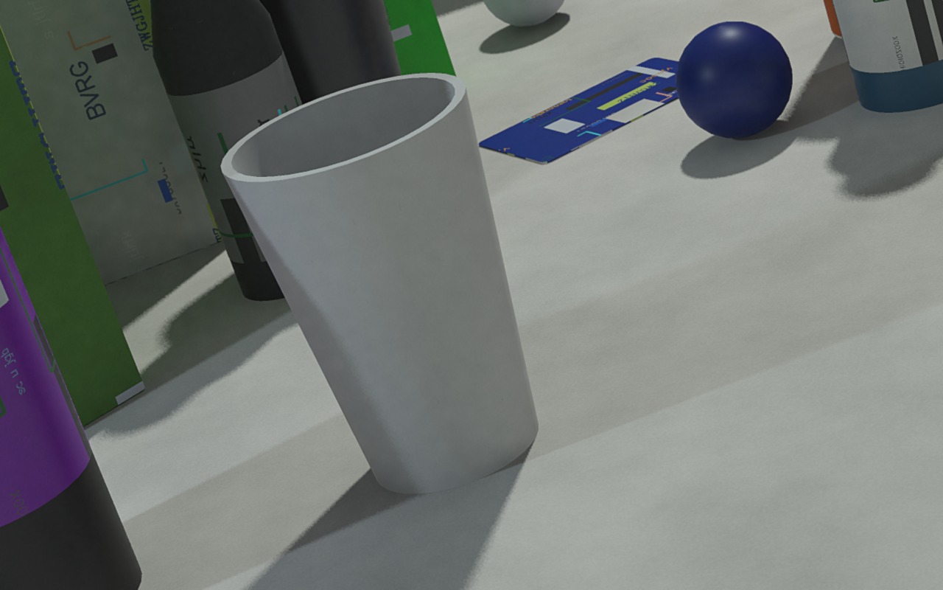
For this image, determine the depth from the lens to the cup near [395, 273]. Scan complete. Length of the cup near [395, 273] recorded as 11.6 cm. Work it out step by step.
Actual size ≈ 11.6 cm (given)
Edges: (327, 95), (510, 462)
Apparent size = √((510 − 327)² + (462 − 95)²) = 410 px
Focal length ≈ 2460 px
Distance from the camera = focal length × actual size / apparent size = 2460 × 11.6 / 410 = 69.6 cm
